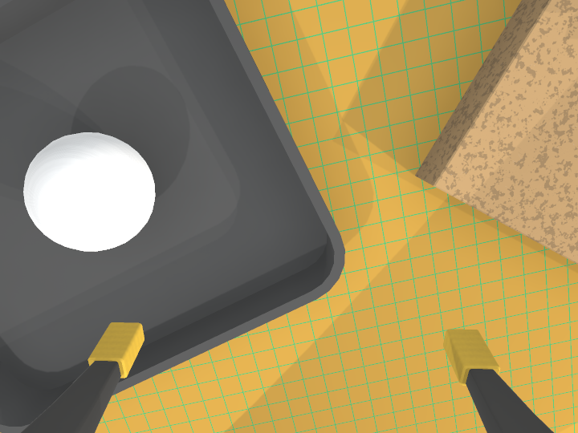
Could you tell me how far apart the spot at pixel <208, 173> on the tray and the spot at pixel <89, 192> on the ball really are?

80 mm.

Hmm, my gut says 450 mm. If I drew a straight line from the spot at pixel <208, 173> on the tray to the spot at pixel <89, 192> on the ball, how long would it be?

80 mm.

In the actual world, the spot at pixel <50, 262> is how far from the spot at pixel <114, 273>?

42 mm.

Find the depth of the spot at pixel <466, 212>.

284 mm.

